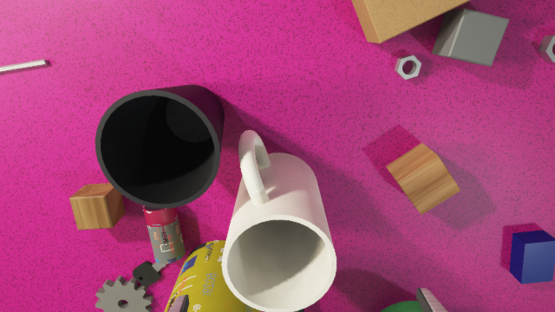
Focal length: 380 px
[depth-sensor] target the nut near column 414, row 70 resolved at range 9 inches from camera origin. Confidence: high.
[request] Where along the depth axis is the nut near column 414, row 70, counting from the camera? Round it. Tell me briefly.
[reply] The stated value is 9 inches.
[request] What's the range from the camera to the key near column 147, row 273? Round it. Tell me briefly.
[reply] It's 11 inches away.
